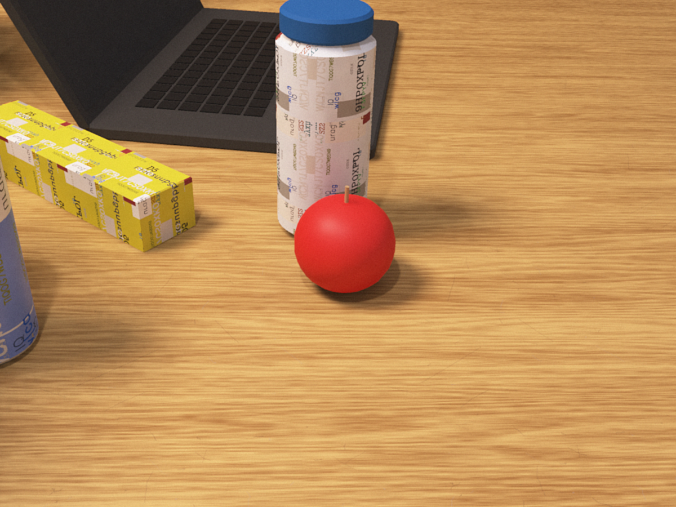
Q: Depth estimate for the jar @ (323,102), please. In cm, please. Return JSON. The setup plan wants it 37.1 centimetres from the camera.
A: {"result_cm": 45.7}
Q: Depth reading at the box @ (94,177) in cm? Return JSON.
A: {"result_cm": 50.3}
